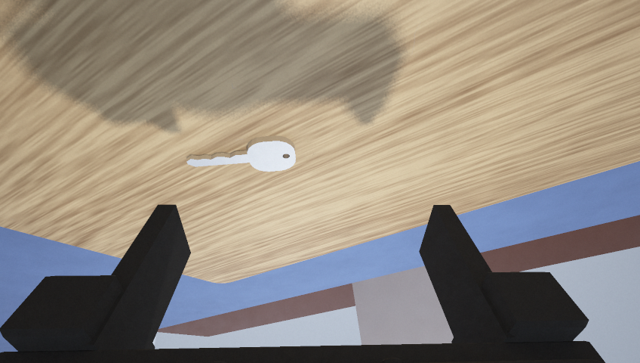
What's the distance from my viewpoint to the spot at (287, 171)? approximately 18.2 centimetres
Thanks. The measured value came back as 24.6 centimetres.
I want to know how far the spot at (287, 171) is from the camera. 24.6 centimetres
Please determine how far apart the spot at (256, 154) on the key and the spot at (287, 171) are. approximately 3.7 centimetres
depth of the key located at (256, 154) approximately 21.7 centimetres
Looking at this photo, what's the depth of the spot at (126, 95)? approximately 17.1 centimetres
